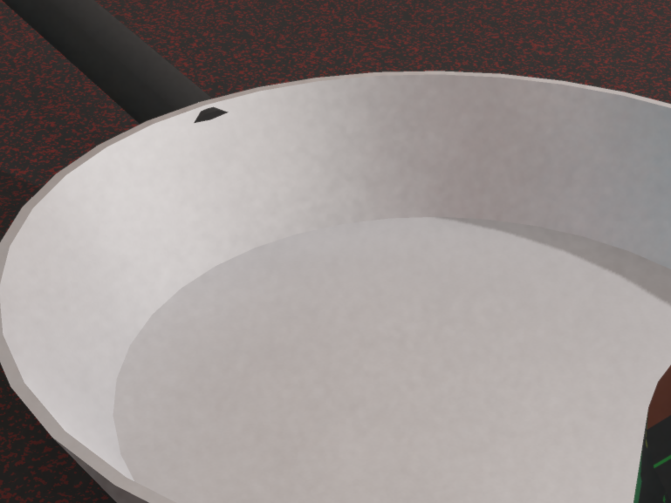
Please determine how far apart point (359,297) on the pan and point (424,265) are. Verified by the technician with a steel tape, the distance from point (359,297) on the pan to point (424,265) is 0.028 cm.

Roughly 0.028 meters. The 0.028 cm figure must have the wrong number or unit.

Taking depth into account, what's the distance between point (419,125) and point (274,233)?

0.061 meters

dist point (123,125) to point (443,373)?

0.201 meters

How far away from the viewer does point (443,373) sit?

0.361 meters

